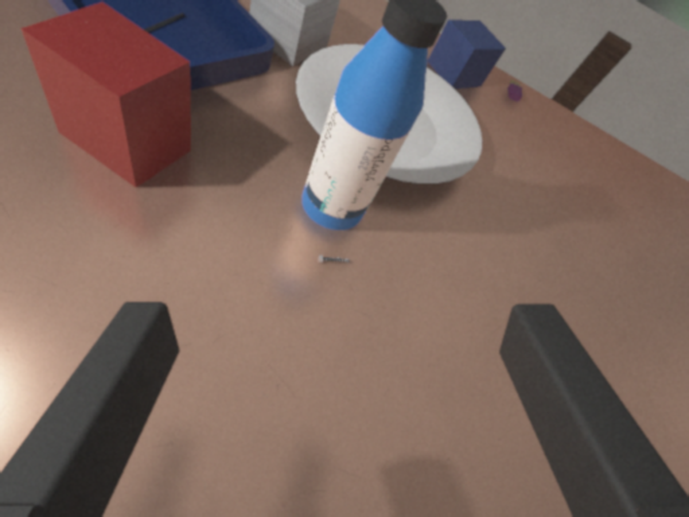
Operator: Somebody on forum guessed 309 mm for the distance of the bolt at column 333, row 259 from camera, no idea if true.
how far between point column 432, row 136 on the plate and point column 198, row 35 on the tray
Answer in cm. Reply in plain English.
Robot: approx 24.3 cm
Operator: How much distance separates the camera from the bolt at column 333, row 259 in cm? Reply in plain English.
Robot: It's roughly 29.6 cm from the lens.
